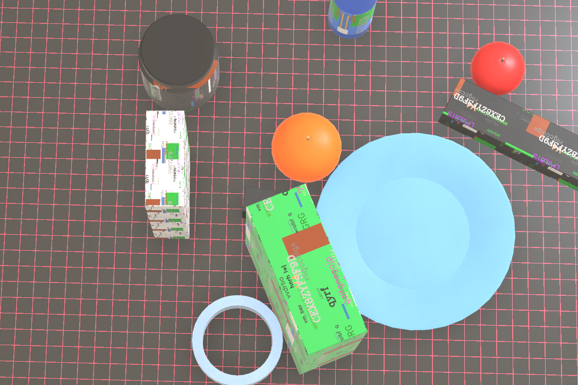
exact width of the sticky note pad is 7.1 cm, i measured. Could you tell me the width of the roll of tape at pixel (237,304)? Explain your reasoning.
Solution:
Distance ≈ 160.6 cm
Endpoints: (205, 373), (269, 308)
Apparent size = √((269 - 205)² + (373 - 308)²) = 91 px
Focal length ≈ 1490 px
Actual size = distance × apparent size / focal length = 160.6 × 91 / 1490 = 9.8 cm
